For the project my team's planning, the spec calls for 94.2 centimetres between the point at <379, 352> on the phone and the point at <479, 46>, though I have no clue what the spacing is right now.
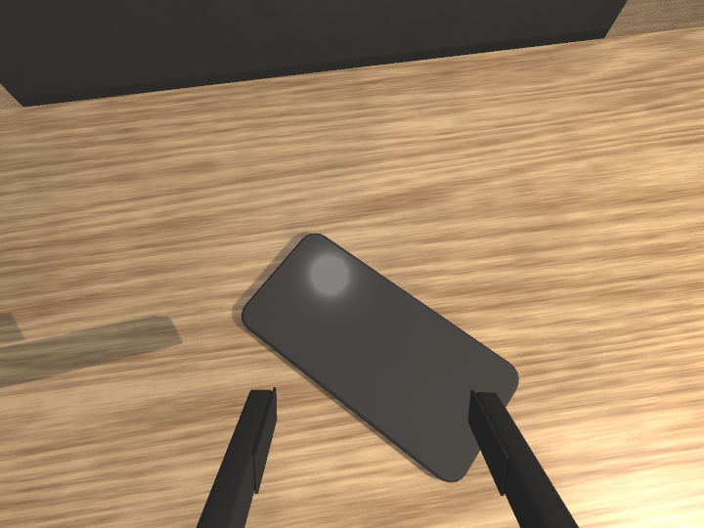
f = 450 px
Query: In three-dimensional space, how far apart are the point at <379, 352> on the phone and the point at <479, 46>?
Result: about 64.5 centimetres
